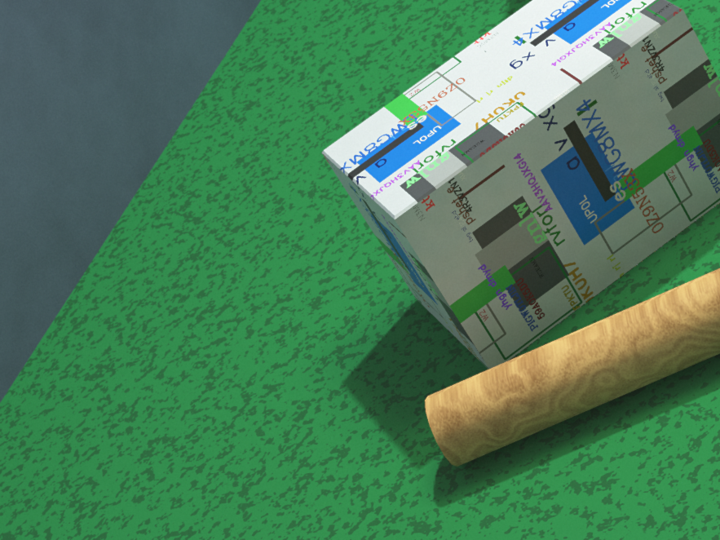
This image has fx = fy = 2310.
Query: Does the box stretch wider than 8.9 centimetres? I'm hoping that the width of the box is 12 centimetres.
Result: Yep.
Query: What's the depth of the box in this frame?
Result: Roughly 77.3 centimetres.
